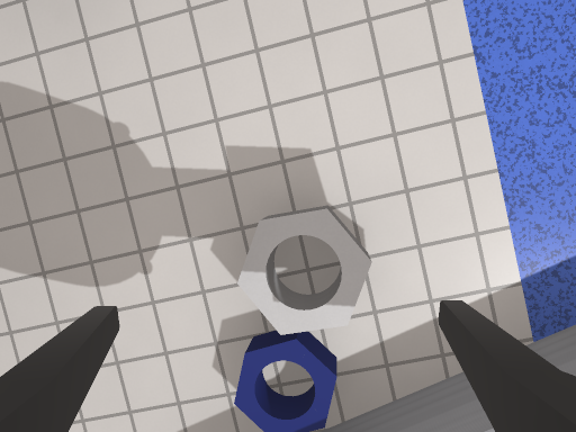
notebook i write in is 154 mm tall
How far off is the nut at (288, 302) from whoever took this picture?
153 mm.
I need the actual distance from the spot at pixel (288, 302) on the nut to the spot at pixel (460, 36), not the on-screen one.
108 mm.
